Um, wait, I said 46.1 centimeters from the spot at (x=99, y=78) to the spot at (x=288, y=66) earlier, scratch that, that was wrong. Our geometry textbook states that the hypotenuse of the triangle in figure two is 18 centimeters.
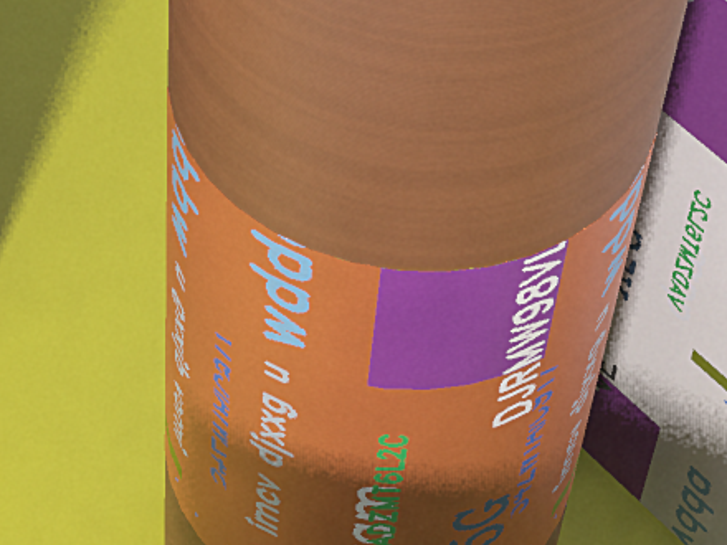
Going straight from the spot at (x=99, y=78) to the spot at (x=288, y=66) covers 26.7 centimeters.
